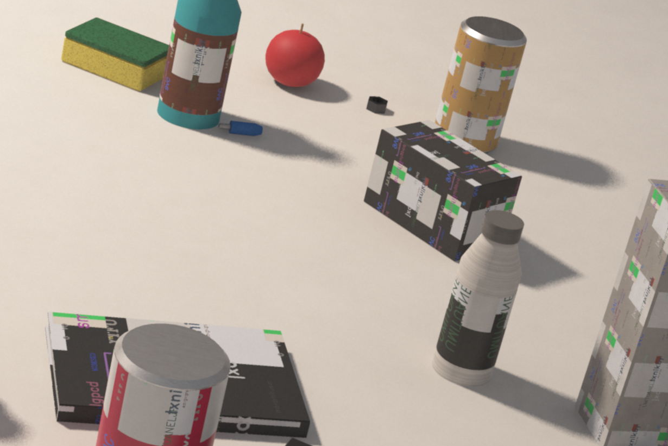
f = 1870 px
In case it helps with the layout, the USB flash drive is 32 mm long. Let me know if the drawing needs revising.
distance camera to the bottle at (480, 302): 1402 mm.
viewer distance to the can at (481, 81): 1794 mm.
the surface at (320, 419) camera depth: 1348 mm.
